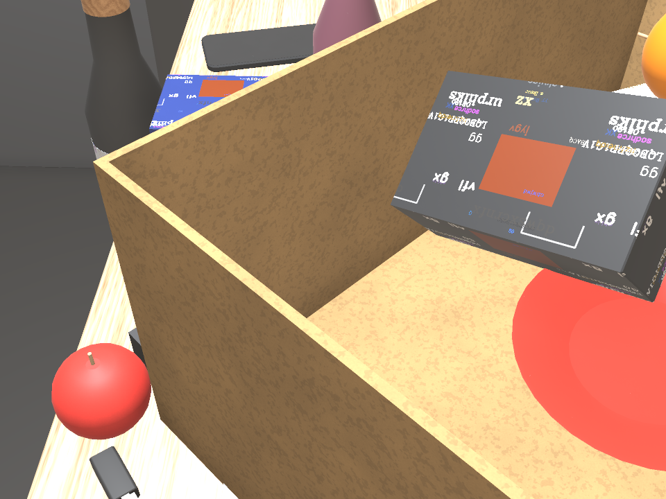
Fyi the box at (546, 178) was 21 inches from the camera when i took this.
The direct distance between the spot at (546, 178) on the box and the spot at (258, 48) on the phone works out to 26 inches.
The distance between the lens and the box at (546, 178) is 21 inches.
